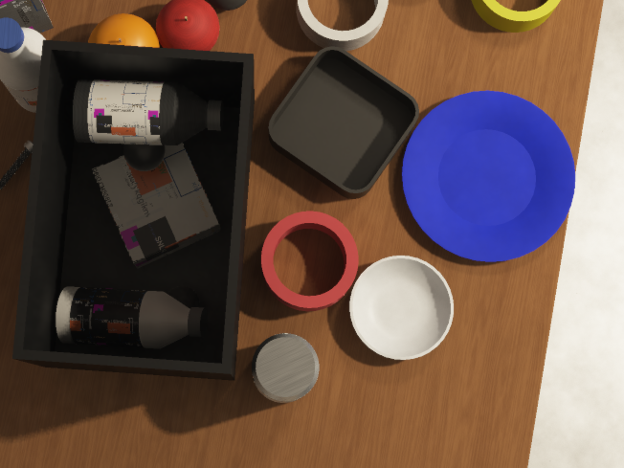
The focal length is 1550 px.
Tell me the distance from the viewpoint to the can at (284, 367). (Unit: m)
Roughly 1.51 meters.
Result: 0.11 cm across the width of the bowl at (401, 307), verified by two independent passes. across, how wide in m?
0.11 cm can't be right. It looks like about 0.11 meters.
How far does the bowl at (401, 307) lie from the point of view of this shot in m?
Roughly 1.63 meters.
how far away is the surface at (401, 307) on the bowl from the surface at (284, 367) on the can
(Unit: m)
Roughly 0.18 meters.
